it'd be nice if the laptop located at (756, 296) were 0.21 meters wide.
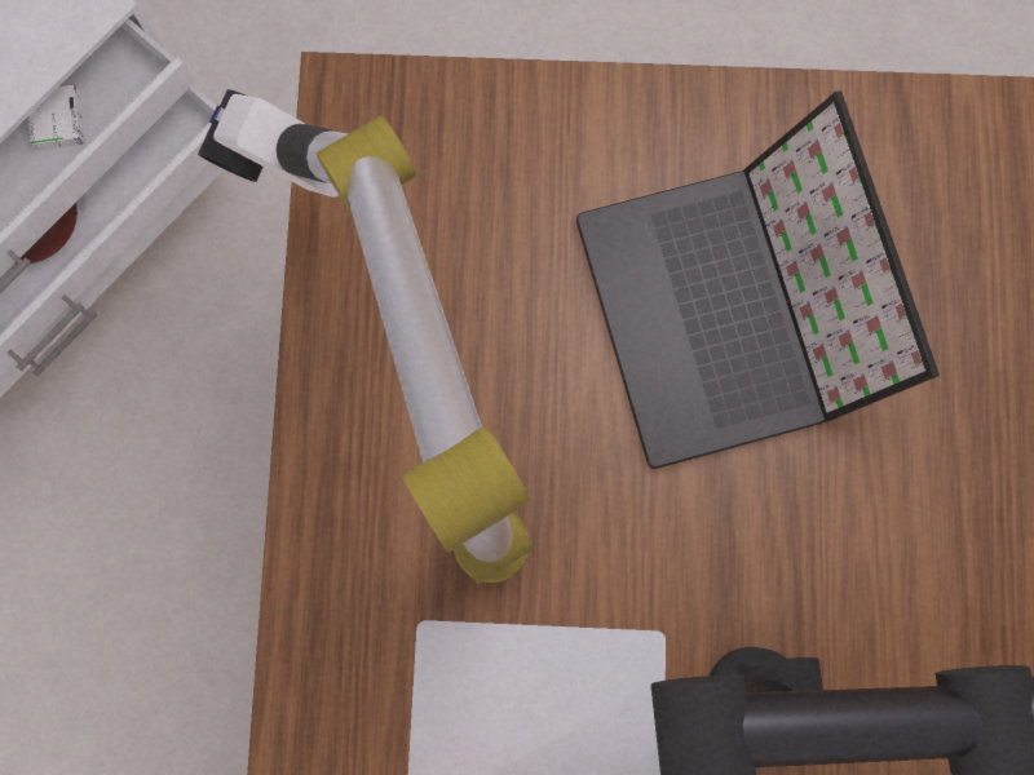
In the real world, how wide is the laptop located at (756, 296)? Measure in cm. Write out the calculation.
Distance from the camera ≈ 127.5 cm
Endpoints: (609, 333), (891, 235)
Span in the image = √((891 − 609)² + (333 − 235)²) = 299 px
Focal length ≈ 1180 px
Real span = distance from the camera × span in the image ÷ focal length = 127.5 × 299 ÷ 1180 = 32.3 cm
